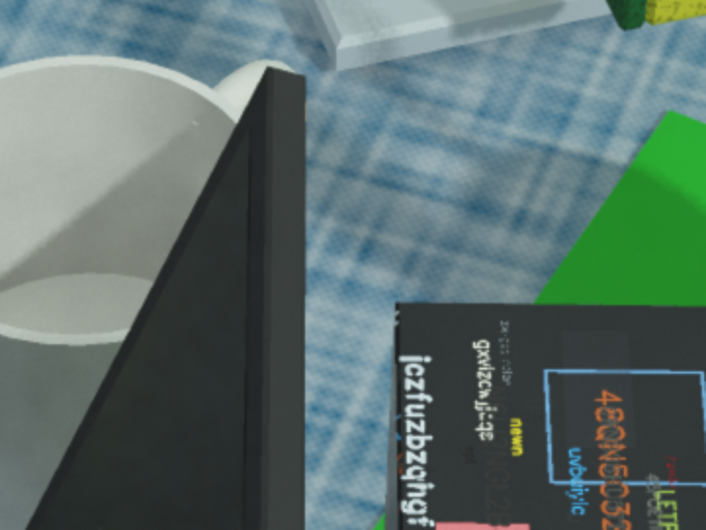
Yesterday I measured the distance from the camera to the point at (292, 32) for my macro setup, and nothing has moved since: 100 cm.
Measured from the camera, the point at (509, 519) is 66 cm away.
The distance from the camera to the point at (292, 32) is 100 cm.
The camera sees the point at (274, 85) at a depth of 71 cm.
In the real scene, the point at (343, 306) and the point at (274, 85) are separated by 23 cm, point to point.
